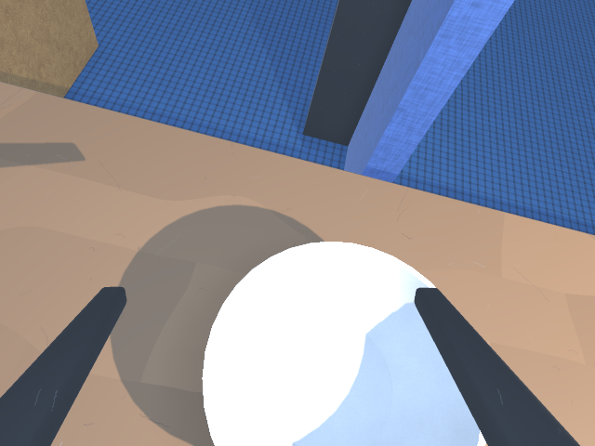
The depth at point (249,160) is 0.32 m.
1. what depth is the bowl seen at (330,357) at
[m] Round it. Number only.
0.25
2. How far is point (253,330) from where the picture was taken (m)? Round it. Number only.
0.24
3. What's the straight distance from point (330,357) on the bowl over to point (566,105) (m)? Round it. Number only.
2.47
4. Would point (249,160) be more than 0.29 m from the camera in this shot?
yep
